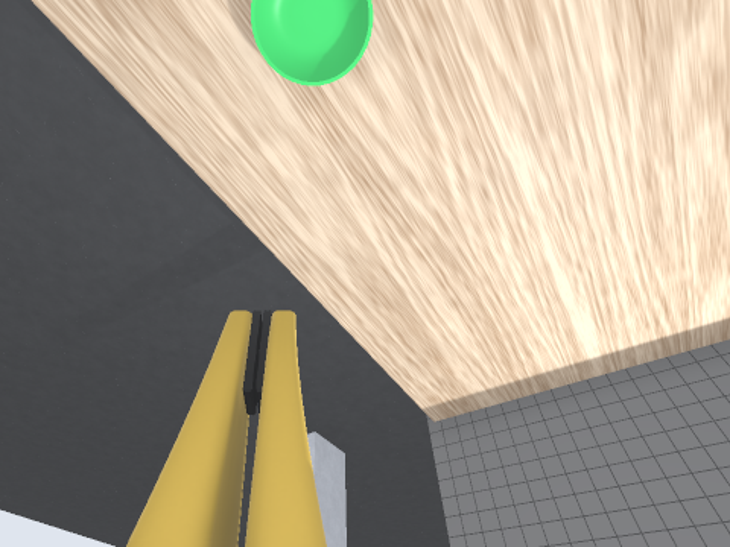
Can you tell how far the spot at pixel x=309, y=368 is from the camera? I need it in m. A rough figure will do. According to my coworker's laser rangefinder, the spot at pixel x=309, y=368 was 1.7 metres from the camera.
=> 1.7 metres
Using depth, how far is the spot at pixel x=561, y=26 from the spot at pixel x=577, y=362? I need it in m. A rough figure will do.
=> 0.39 metres
